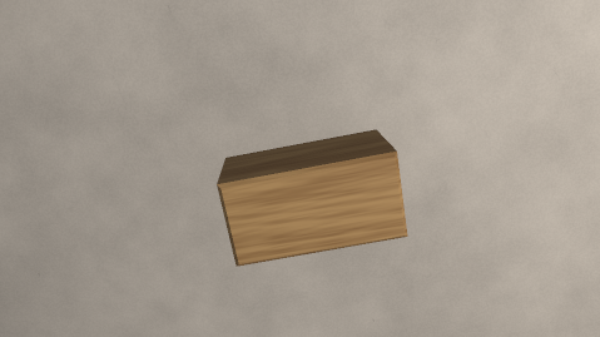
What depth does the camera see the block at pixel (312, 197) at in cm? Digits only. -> 17.1
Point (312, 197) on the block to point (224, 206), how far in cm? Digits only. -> 3.1
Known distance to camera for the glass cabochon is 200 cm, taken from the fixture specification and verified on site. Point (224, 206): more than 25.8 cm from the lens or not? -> Nope
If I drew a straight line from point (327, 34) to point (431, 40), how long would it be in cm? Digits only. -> 4.1
